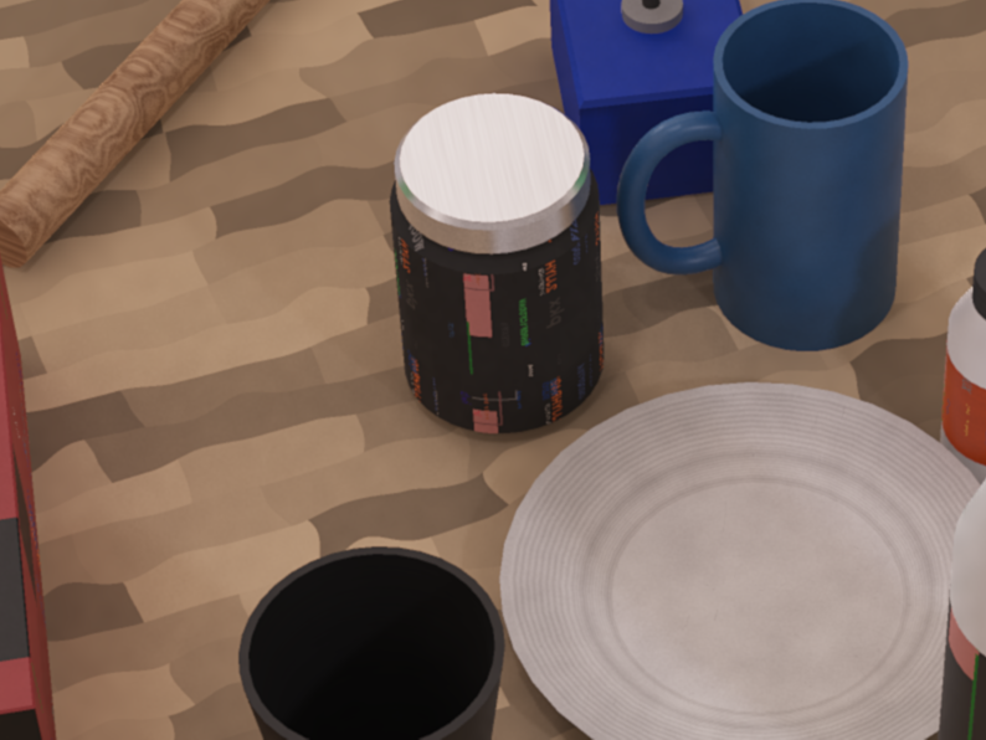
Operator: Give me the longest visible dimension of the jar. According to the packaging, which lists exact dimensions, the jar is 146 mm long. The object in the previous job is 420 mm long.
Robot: 146 mm
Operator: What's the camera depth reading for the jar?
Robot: 1415 mm
